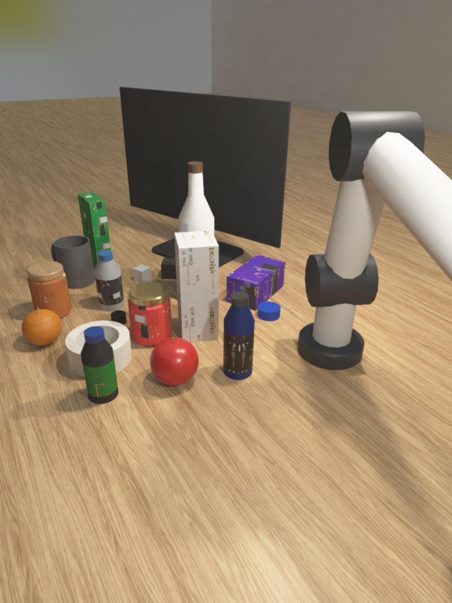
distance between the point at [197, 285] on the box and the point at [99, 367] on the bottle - 235mm
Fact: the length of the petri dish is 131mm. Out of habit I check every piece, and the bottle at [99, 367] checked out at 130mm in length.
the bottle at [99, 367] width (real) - 47mm
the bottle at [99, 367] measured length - 130mm
